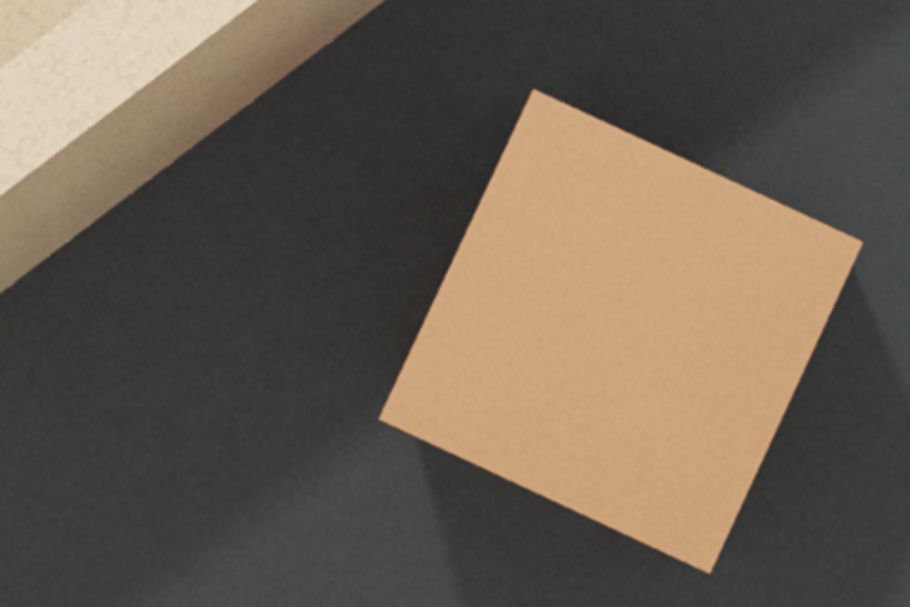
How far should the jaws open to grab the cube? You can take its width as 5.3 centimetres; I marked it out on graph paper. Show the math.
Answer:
Physical span ≈ 5.3 cm (given)
No estimate is needed, so the answer is 5.3 cm.
